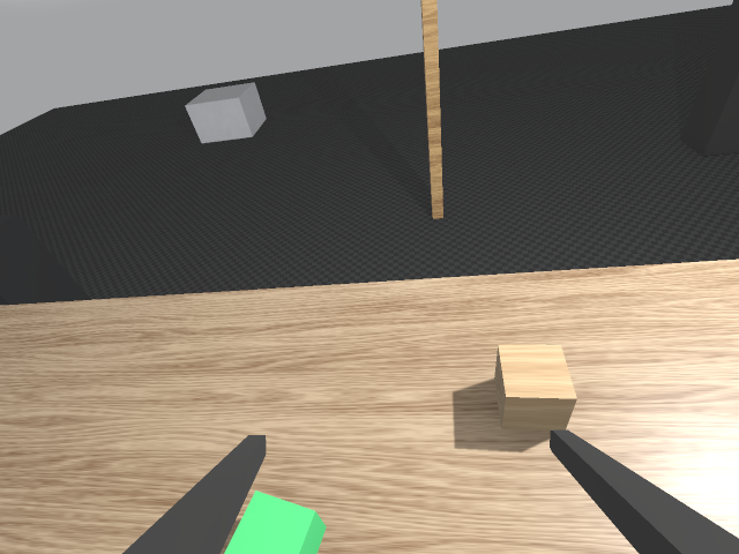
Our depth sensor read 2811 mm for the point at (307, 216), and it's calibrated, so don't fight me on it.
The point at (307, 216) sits 2811 mm from the camera.
